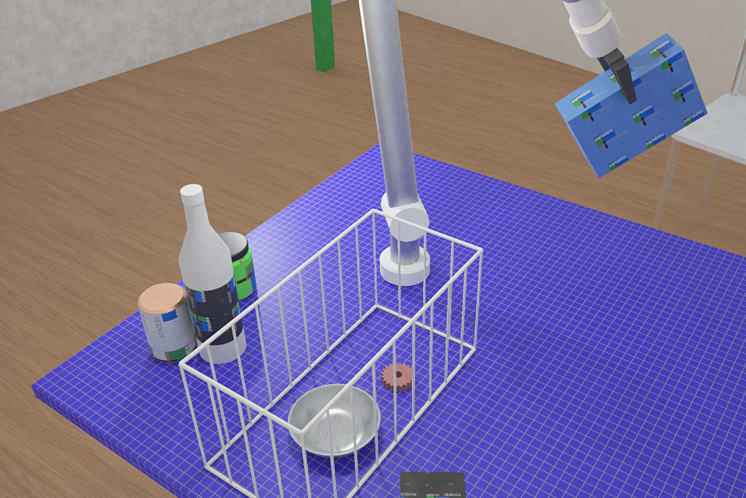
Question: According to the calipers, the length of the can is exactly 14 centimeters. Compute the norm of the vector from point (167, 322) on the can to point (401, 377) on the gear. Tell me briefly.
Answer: Straight line: 40.7 centimeters.

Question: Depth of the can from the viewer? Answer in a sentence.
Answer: That's 127.3 centimeters.

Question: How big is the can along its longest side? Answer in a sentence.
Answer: It's 14 centimeters, as stated.

